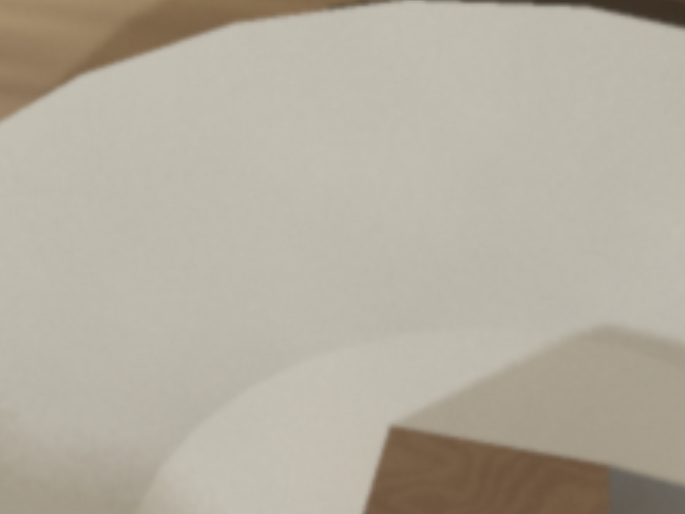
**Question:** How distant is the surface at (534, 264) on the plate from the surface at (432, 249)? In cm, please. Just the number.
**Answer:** 1.1

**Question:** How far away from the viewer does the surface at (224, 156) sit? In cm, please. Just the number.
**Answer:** 11.4

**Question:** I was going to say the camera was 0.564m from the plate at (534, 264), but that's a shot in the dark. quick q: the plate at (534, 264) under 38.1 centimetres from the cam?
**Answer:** yes

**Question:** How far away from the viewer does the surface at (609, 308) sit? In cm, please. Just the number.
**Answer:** 11.9

